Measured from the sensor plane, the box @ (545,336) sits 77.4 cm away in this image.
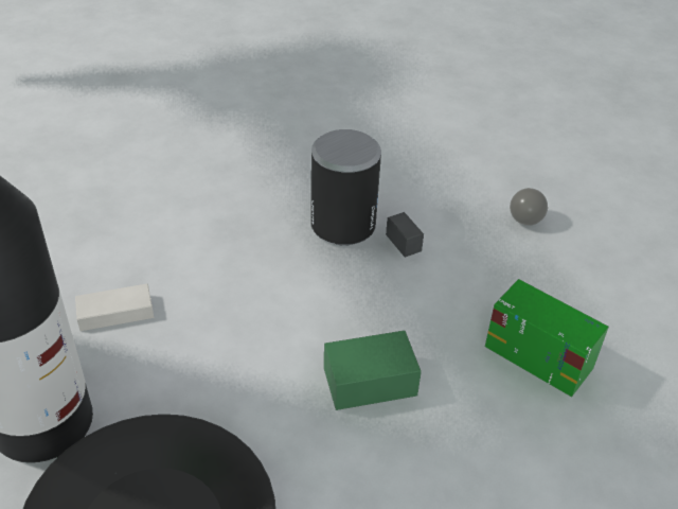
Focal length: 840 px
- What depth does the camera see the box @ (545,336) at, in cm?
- The depth is 77.4 cm.
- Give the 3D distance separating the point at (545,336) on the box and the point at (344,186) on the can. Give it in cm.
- 25.6 cm
